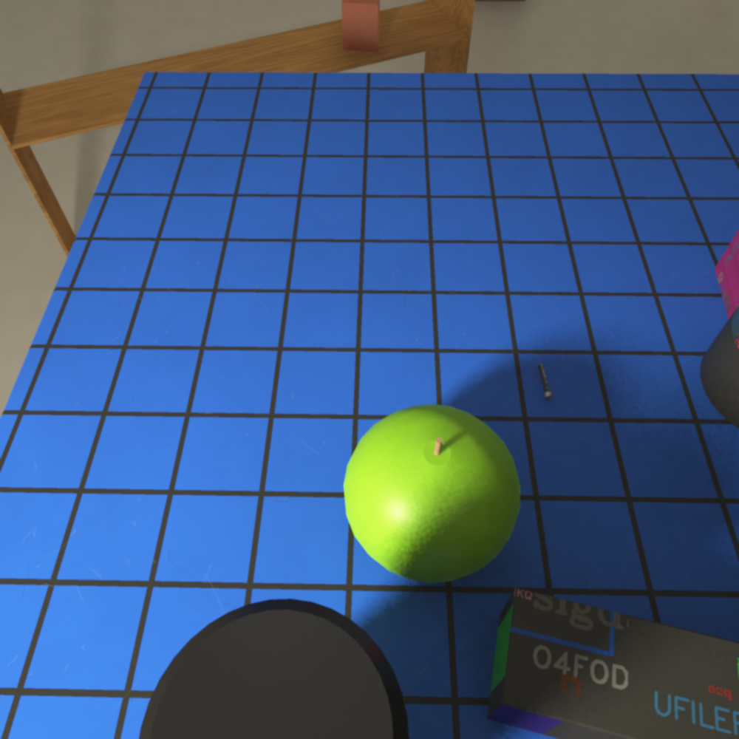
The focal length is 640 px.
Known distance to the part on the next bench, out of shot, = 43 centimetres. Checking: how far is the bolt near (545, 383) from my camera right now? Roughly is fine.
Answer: Approx. 35 centimetres
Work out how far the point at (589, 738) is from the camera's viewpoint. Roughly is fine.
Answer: Approx. 24 centimetres
